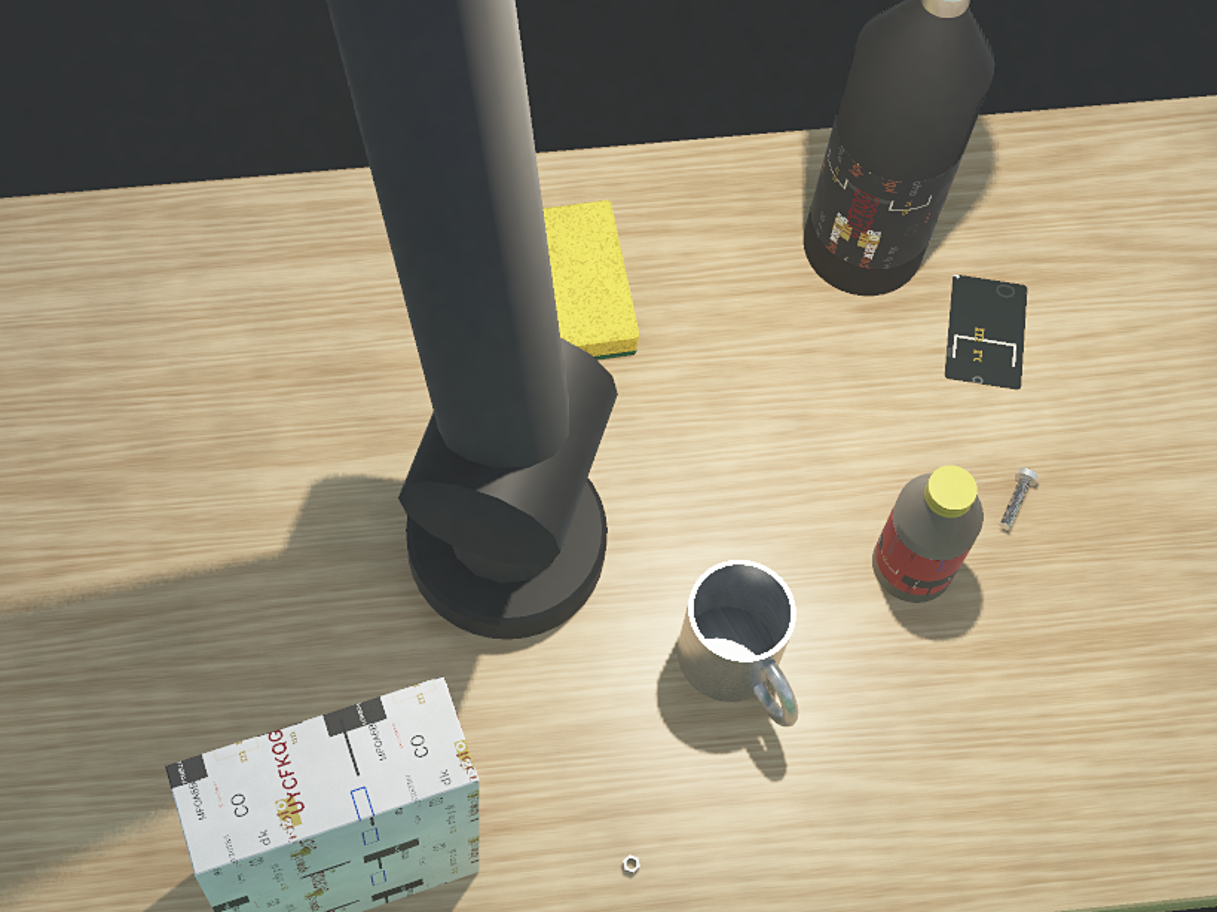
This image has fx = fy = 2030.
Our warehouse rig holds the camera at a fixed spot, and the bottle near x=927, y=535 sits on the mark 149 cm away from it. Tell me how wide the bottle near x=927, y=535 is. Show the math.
Depth ~ 149.0 cm (given)
Edges: (891, 514), (968, 552)
Size in the image = sqrt((968 - 891)**2 + (552 - 514)**2) = 86 px
Real size = depth * size in the image / focal length = 149.0 * 86 / 2030 = 6.3 cm
